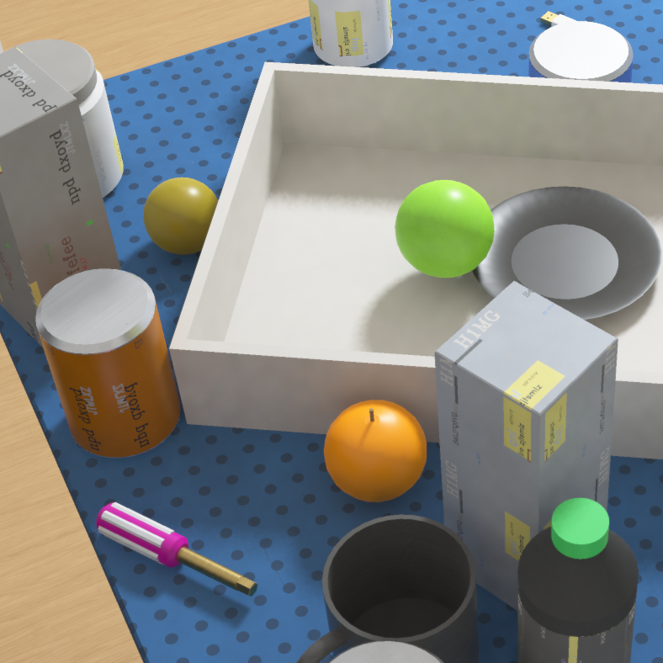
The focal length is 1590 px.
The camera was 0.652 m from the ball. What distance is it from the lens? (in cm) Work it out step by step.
Distance from the camera: about 65.2 cm (your figure)
So the depth is 65.2 cm.
